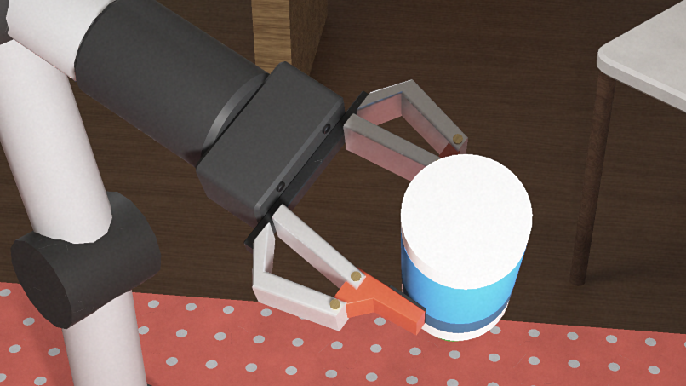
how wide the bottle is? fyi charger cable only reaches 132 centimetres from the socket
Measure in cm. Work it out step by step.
Depth: about 43.9 cm
Opposite edges: (401, 247), (525, 247)
Size in pixels = 525 - 401 = 124 px
Focal length: about 1140 px
Physical size = depth * size in pixels / focal length = 43.9 * 124 / 1140 = 4.8 cm
